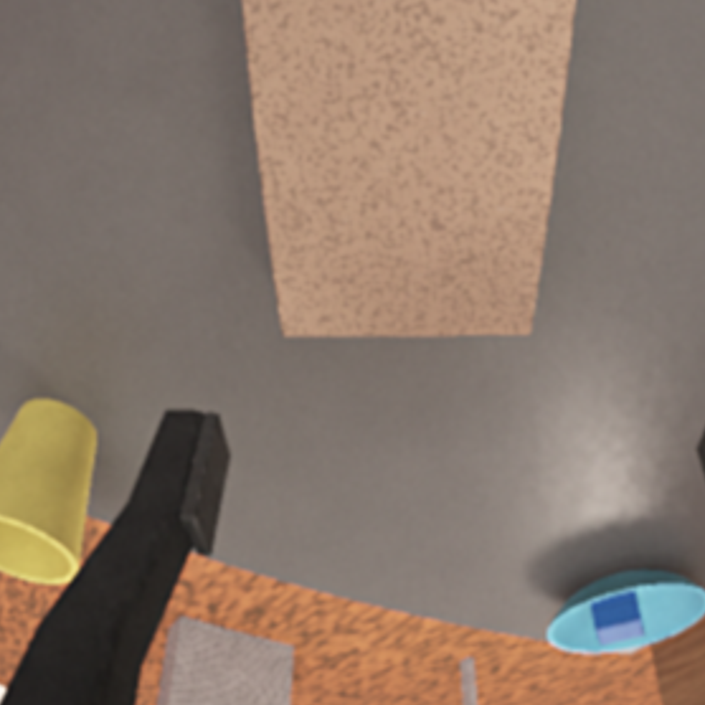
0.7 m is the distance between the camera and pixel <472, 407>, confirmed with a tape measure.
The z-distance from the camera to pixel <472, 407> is 0.7 m.
